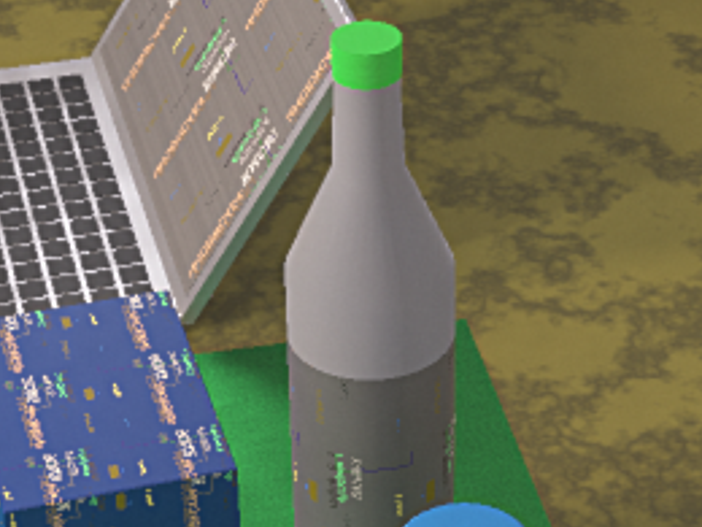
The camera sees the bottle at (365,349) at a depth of 113.1cm.
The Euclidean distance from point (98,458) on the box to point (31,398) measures 6.1cm.
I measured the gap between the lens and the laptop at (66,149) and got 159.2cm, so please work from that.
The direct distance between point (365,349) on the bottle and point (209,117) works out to 38.7cm.
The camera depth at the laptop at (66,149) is 159.2cm.
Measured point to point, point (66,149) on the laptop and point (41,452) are 38.4cm apart.
